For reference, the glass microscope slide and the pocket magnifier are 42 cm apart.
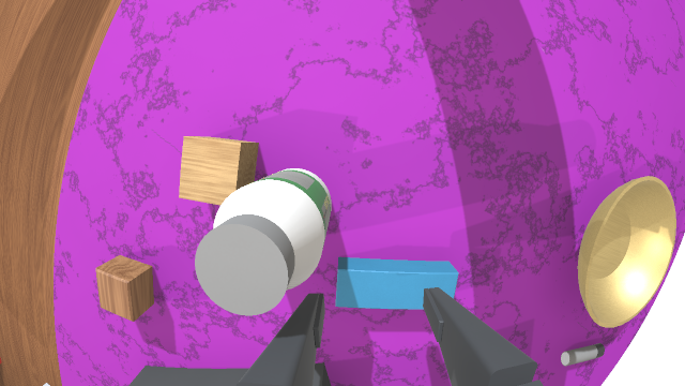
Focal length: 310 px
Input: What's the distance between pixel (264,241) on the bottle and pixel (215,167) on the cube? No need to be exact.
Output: 9 cm
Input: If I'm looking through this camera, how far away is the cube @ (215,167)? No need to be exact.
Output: 16 cm
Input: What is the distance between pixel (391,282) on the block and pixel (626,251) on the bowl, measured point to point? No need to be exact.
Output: 22 cm
